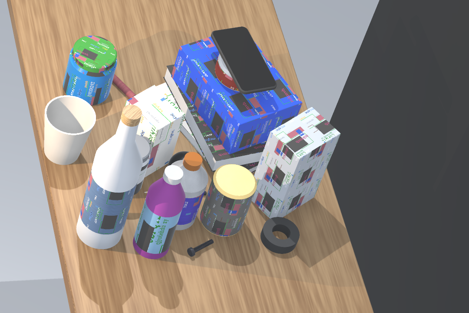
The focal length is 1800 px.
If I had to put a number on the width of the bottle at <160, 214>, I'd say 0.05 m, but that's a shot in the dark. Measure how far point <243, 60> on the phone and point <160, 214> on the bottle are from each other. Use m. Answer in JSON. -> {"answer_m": 0.34}
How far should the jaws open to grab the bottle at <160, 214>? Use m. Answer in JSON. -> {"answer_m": 0.06}
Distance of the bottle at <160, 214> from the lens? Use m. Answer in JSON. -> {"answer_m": 2.87}
